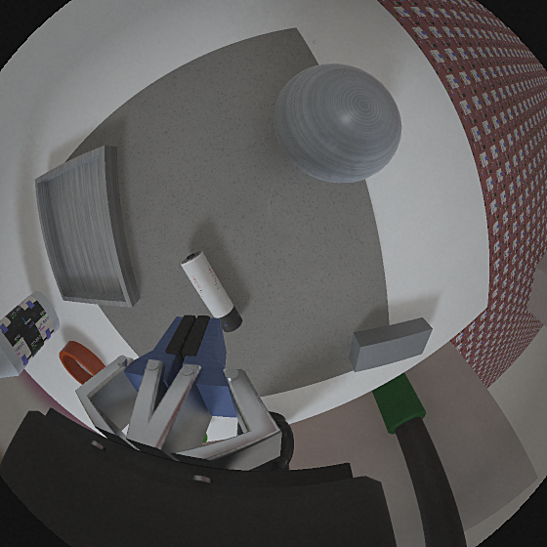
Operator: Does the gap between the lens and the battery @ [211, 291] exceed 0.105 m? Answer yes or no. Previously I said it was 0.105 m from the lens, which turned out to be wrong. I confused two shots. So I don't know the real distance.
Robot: Yes
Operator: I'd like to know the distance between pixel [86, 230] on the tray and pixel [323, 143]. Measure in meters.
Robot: 0.195
